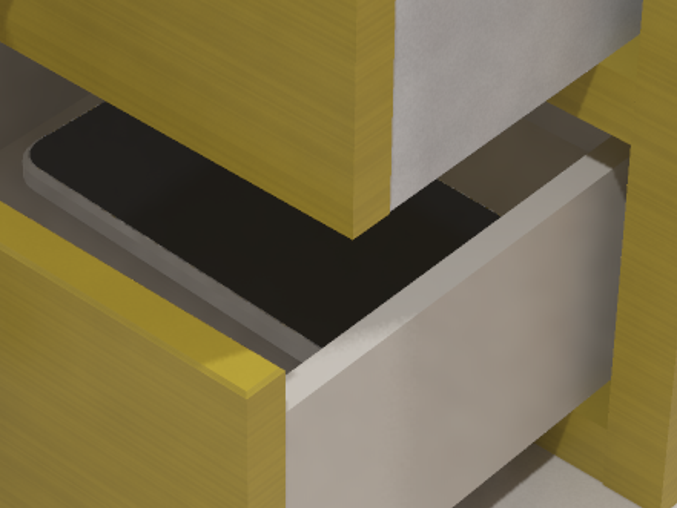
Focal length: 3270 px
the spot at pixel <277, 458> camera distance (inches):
27.5
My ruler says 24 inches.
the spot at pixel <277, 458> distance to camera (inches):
24
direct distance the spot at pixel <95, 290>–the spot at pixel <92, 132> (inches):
5.9
